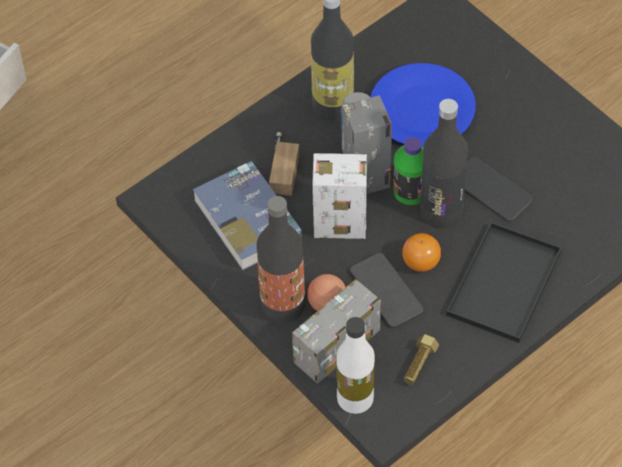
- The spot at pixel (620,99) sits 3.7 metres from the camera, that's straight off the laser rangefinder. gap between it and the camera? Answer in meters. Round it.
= 3.7
